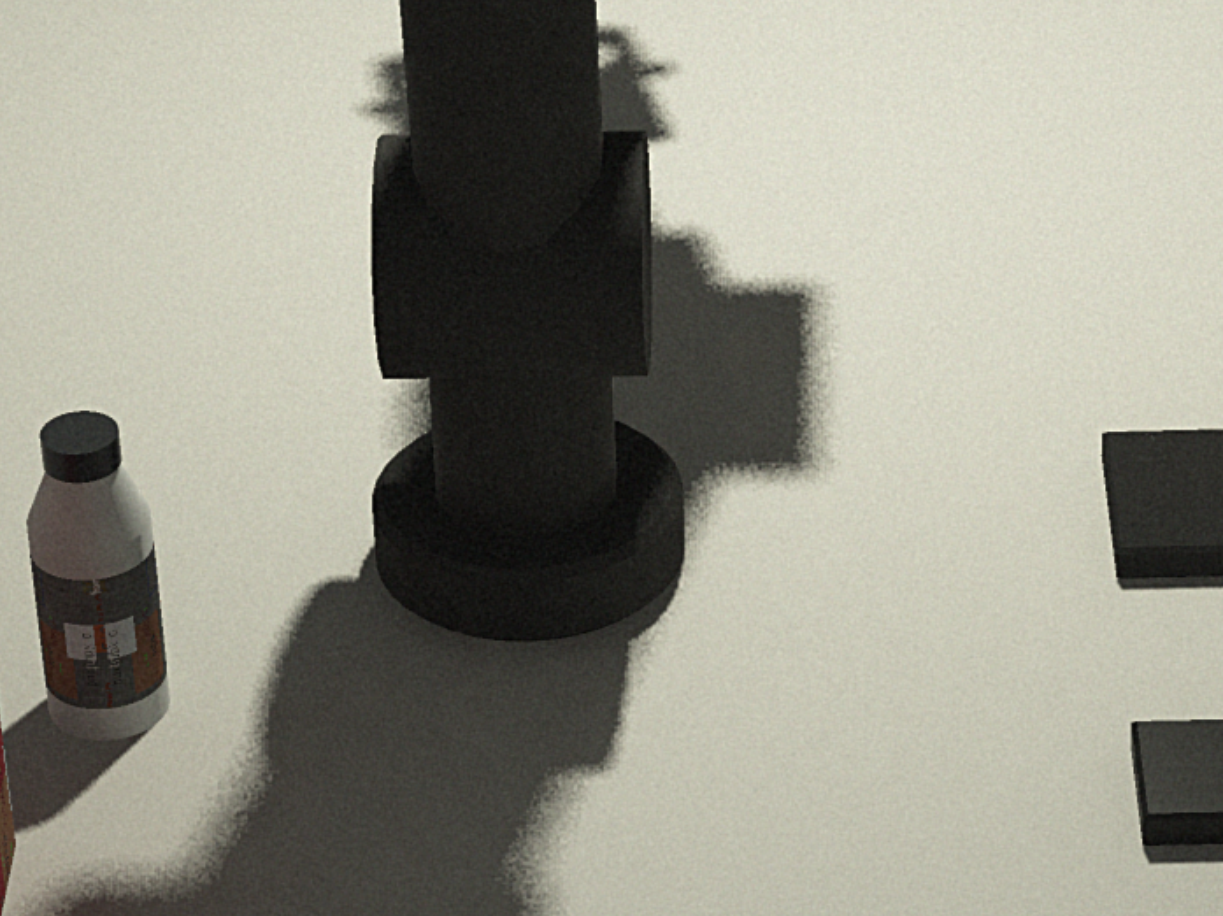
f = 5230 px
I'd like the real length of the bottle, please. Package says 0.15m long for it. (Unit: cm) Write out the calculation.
Real size = 15.0 cm (your figure)
There's nothing to calculate: the length is 15.0 cm.
